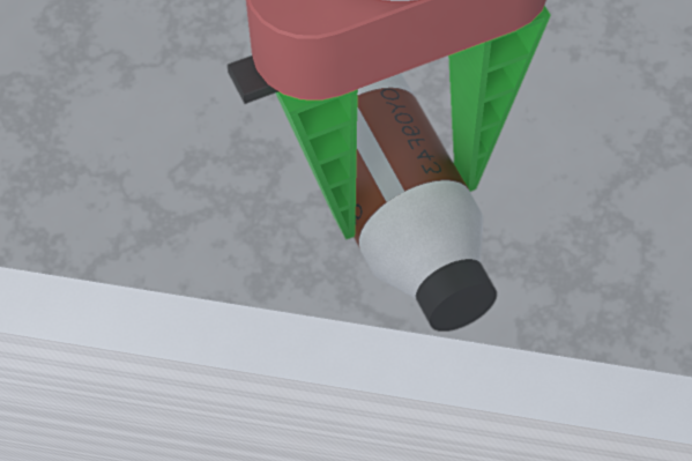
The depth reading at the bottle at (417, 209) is 0.868m.
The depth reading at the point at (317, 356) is 0.589m.
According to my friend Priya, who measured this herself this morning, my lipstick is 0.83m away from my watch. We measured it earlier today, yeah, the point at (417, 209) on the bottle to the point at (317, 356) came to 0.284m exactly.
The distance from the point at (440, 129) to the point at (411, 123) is 1.061m.
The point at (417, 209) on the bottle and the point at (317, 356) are 0.284m apart.
